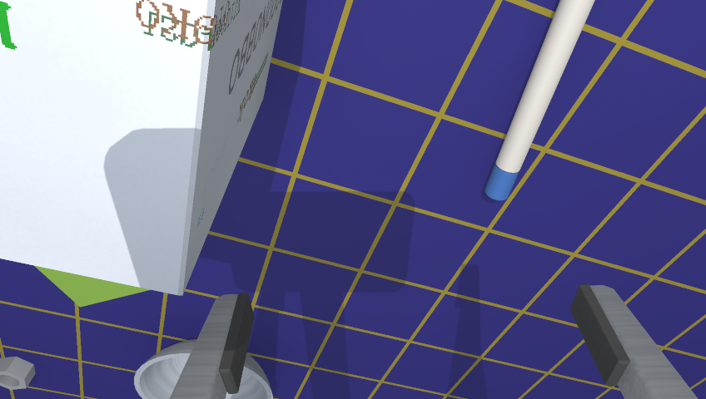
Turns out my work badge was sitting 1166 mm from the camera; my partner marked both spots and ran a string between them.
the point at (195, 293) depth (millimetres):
238
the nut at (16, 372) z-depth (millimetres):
274
